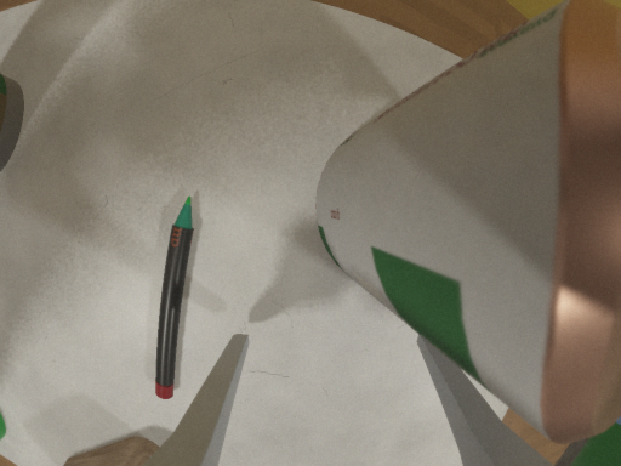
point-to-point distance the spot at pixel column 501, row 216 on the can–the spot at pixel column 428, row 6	16.7 centimeters
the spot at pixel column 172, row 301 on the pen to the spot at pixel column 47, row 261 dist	7.6 centimeters
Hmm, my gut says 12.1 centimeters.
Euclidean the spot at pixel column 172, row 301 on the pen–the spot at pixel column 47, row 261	7.6 centimeters
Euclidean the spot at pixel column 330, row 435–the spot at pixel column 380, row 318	7.6 centimeters
